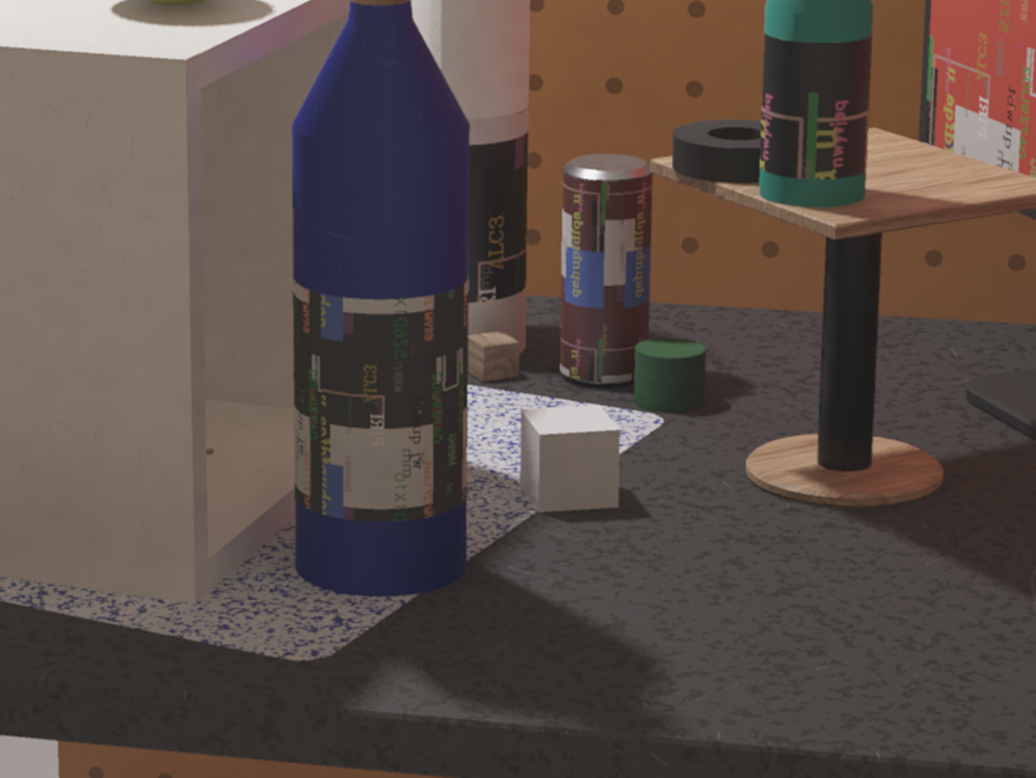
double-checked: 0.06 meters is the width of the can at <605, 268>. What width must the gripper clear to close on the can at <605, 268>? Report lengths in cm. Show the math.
Real span = 6.0 cm (given)
There's nothing to calculate: the width is 6.0 cm.
